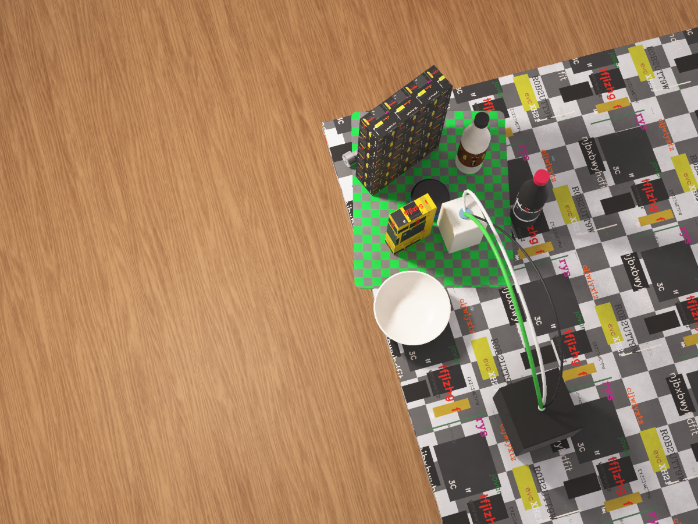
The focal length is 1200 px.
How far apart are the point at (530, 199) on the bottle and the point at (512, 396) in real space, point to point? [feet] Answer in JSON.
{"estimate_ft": 1.3}
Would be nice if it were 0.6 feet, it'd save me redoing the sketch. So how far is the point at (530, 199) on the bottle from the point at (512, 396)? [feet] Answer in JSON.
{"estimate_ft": 1.3}
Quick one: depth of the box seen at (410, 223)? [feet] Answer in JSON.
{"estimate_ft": 8}
